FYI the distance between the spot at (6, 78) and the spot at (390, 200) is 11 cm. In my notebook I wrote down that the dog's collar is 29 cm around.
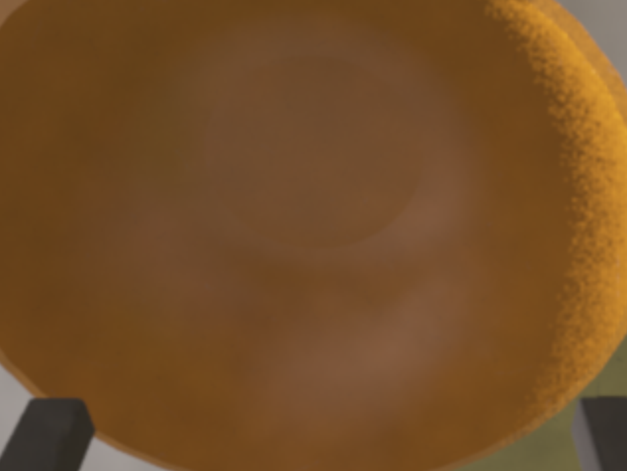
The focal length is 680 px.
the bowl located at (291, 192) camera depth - 21 cm
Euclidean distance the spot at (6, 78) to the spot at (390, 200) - 11 cm
